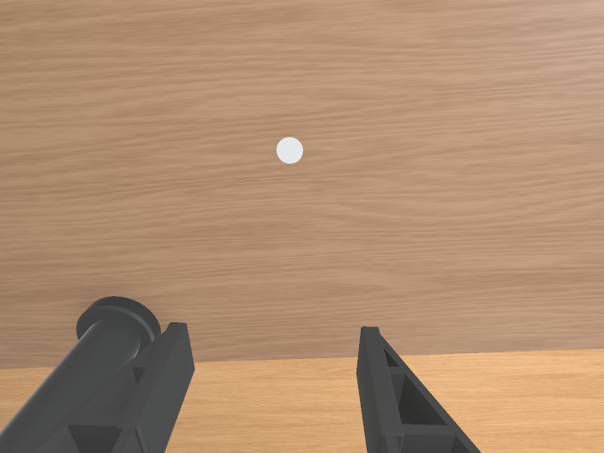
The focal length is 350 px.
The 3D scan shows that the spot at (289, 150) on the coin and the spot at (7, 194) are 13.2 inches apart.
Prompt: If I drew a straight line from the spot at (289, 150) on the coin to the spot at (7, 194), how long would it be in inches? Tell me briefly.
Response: Straight line: 13.2 inches.

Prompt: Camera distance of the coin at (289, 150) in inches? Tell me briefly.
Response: That's 14.9 inches.

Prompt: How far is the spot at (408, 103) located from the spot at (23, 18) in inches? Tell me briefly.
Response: Straight line: 15.1 inches.

